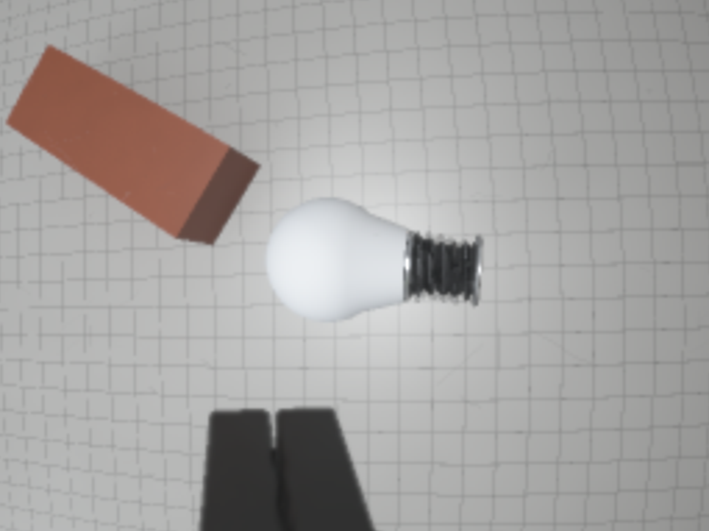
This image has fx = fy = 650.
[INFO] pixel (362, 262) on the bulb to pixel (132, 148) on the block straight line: 3.8 inches
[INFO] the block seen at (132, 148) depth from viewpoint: 9.1 inches
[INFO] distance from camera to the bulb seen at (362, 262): 8.5 inches
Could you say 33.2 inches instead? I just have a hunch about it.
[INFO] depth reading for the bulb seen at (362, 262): 8.5 inches
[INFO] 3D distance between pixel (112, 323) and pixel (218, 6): 5.8 inches
